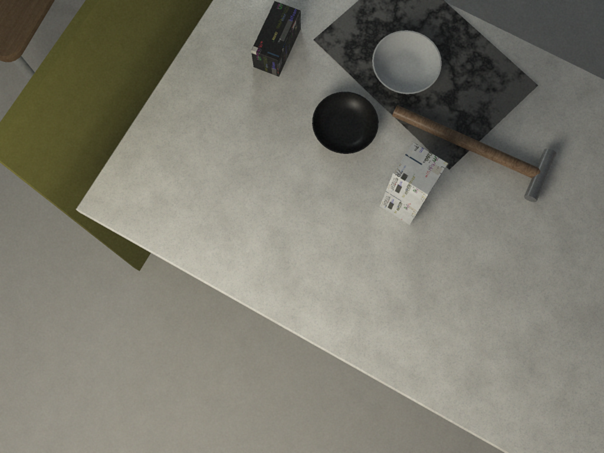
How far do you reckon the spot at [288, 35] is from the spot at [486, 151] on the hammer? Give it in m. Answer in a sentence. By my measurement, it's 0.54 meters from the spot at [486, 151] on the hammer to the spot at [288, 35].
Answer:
That's given as 0.54 meters.
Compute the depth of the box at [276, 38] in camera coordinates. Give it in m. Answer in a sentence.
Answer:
It's 1.7 meters away.
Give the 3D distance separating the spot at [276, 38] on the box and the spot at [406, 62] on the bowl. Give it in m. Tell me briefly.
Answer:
0.33 meters
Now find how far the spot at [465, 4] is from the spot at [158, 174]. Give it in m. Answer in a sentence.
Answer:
It comes to 1.7 meters.
